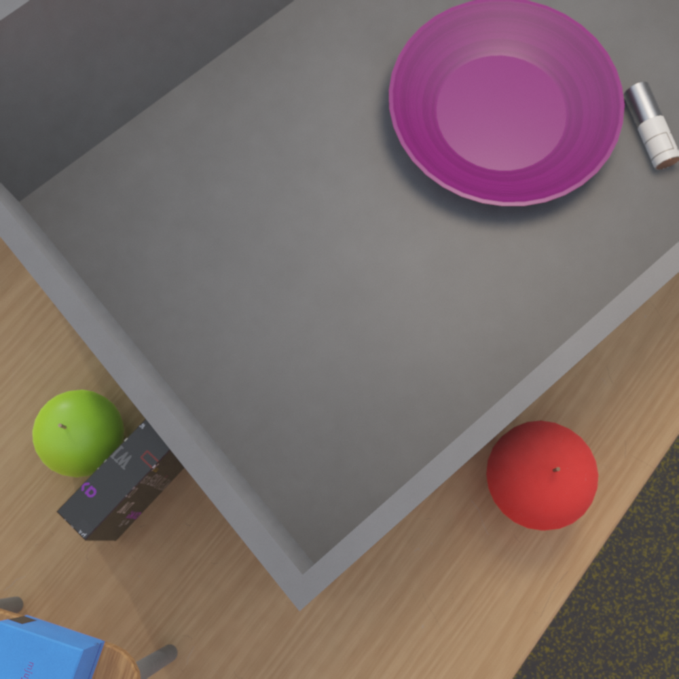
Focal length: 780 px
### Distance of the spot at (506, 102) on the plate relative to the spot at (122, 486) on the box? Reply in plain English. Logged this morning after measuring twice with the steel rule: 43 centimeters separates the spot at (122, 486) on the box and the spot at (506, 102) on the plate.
As the crow flies, the spot at (122, 486) on the box to the spot at (506, 102) on the plate is 43 centimeters.

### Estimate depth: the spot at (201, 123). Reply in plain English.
Relative to the camera, the spot at (201, 123) sits at a depth of 64.8 centimeters.

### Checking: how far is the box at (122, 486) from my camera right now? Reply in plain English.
Along the camera's viewing axis, the box at (122, 486) is 50.6 centimeters out.

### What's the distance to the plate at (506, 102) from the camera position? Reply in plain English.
The plate at (506, 102) sits 64.6 centimeters from the camera.

